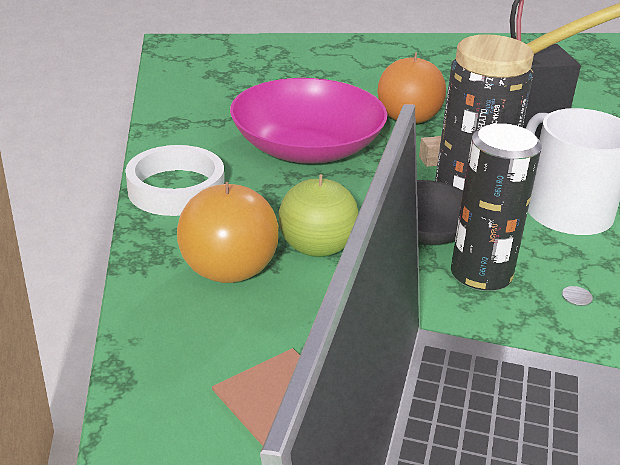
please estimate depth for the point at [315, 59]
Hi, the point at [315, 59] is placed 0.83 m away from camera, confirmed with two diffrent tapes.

0.83 m

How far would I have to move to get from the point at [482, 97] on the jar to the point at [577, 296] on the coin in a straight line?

0.144 m

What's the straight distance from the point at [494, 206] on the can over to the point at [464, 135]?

0.101 m

